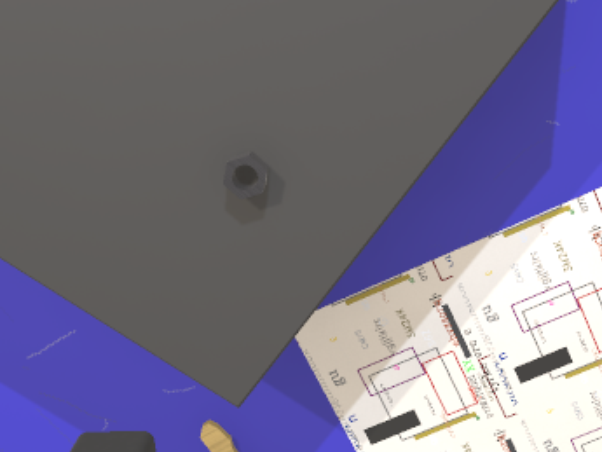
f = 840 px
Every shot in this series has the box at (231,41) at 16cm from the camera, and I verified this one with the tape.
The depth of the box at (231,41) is 16cm.
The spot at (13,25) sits 16.2cm from the camera.
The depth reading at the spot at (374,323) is 21.6cm.
